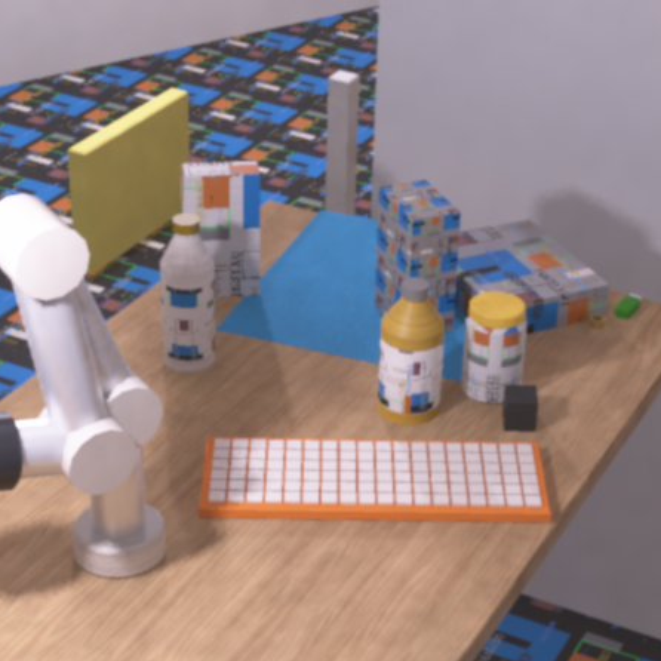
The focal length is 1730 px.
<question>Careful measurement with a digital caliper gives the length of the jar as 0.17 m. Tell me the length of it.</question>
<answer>0.17 m</answer>
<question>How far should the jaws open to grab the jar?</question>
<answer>0.09 m</answer>
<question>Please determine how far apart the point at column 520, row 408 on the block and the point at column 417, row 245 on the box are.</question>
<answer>0.33 m</answer>
